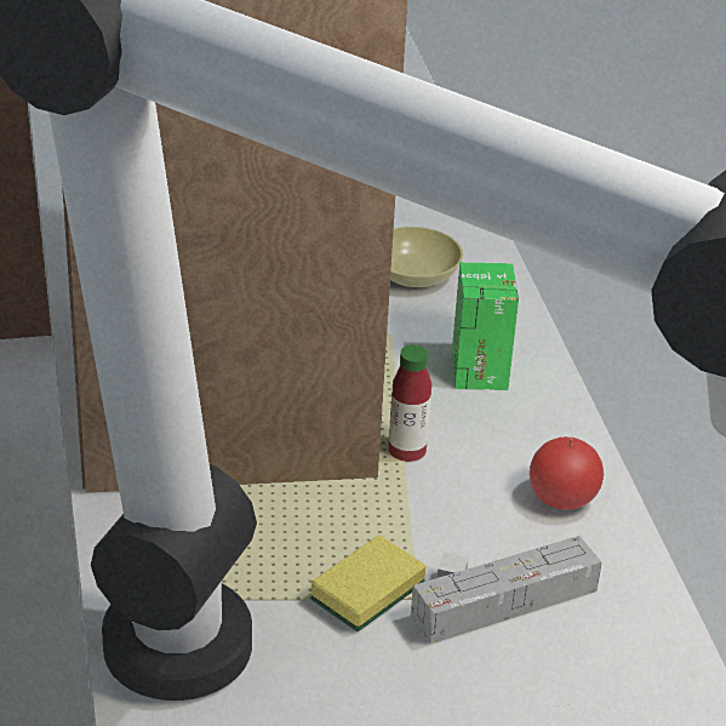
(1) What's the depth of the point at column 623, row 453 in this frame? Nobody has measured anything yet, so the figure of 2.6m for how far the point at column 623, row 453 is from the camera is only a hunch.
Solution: 3.3m
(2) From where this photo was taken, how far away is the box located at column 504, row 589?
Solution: 1.71m
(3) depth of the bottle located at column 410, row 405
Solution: 1.88m
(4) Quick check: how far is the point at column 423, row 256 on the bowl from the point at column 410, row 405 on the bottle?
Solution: 0.41m
